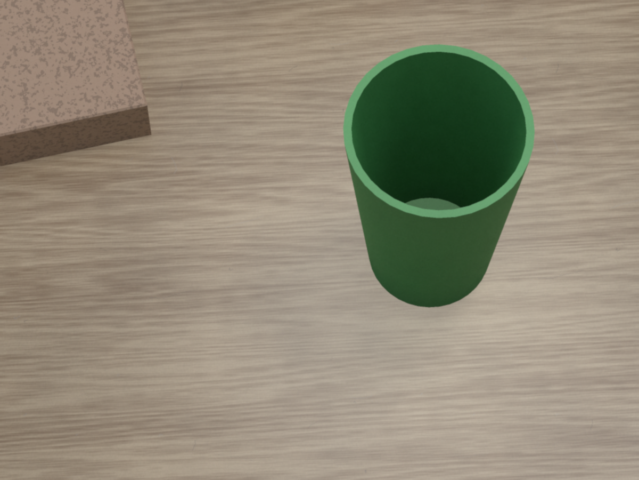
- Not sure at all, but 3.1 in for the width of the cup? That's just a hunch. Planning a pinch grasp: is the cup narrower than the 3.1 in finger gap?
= Yes
